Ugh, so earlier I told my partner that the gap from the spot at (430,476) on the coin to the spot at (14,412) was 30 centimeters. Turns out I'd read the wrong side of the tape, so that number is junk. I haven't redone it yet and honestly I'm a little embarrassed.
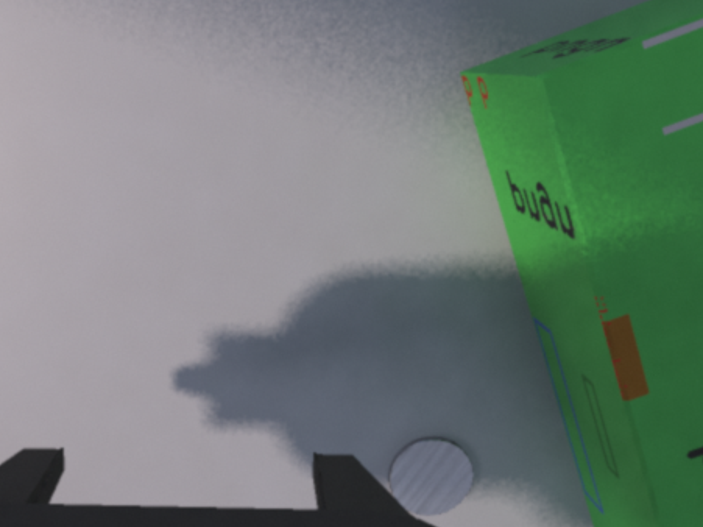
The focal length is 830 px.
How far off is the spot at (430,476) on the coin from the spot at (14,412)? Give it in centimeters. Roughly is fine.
10 centimeters.
